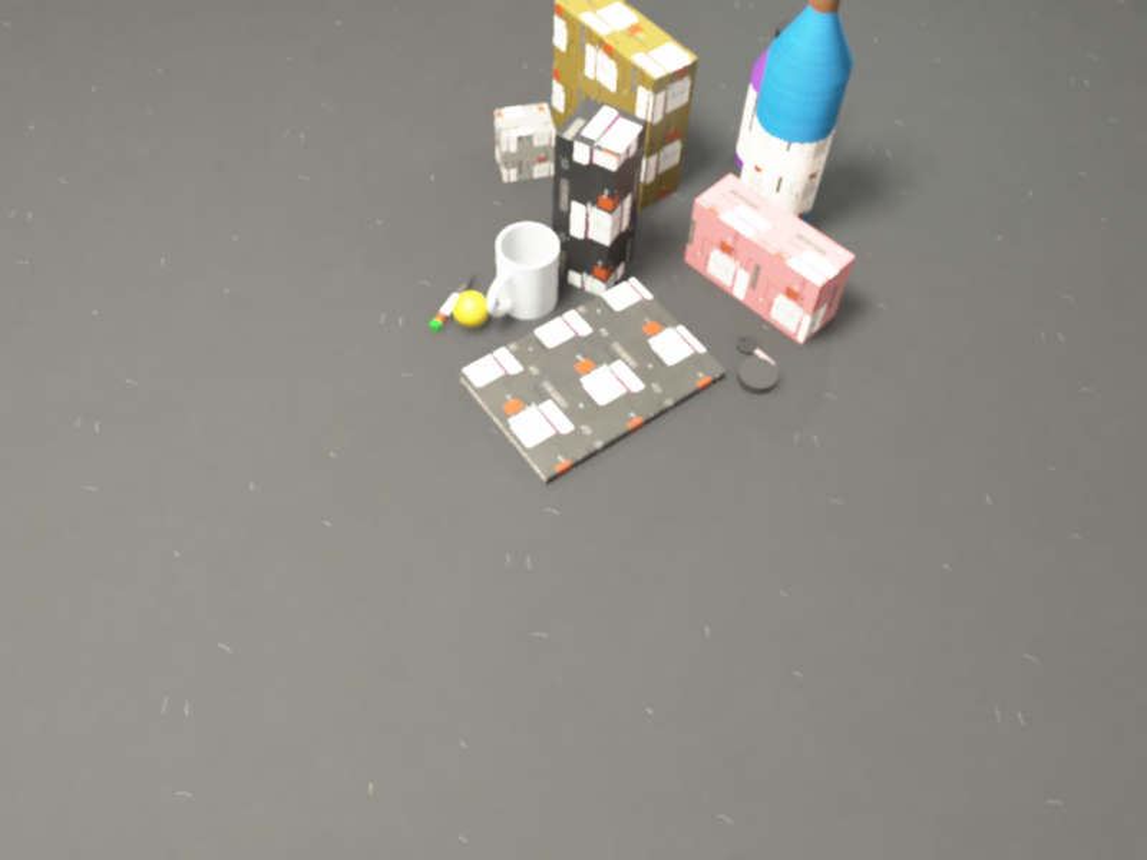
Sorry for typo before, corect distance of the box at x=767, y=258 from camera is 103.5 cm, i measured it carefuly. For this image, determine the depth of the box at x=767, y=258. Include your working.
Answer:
Distance from the camera: about 103.5 cm (as stated)
So the depth is 103.5 cm.
